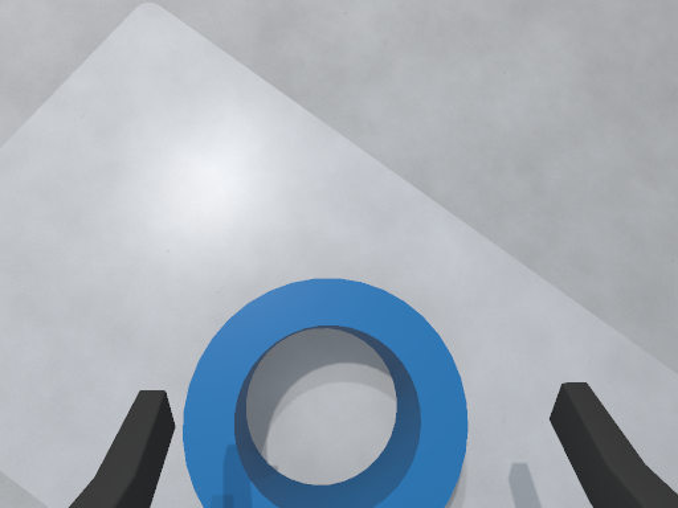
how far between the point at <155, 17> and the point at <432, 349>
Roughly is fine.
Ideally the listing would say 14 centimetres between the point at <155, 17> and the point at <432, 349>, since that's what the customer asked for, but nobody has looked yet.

24 centimetres

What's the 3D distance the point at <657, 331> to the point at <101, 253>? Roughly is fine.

30 centimetres

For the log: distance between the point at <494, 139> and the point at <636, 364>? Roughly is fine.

15 centimetres

